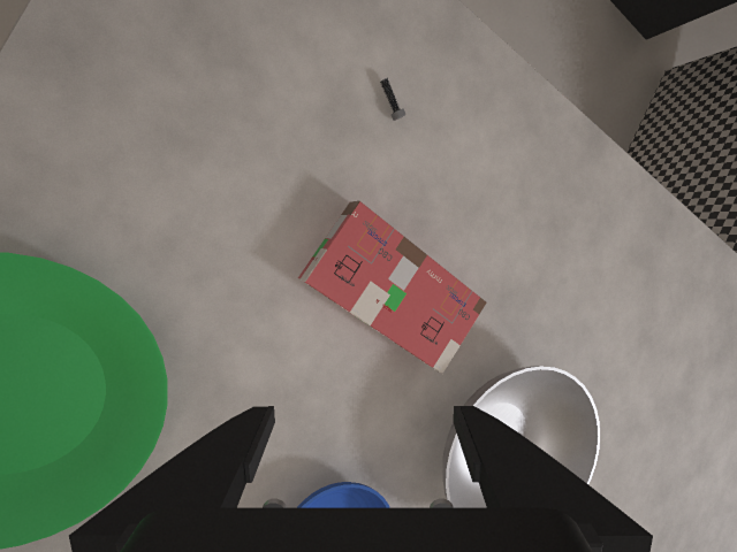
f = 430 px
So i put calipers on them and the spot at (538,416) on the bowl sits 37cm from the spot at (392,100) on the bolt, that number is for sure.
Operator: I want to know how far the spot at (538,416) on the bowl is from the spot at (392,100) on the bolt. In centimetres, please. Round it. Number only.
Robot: 37
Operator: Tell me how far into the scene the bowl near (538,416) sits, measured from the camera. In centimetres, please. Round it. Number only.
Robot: 48
